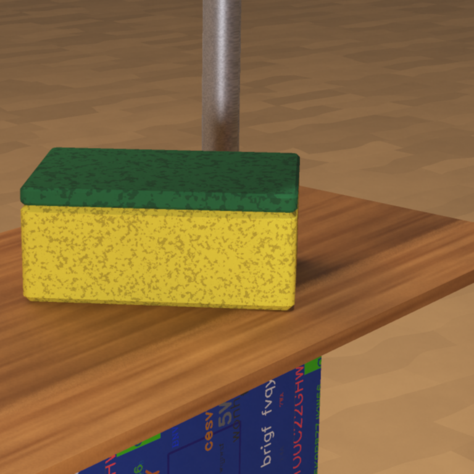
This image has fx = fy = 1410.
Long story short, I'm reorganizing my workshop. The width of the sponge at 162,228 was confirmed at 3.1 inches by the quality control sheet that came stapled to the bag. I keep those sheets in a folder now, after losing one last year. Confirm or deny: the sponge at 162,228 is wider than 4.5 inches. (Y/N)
N
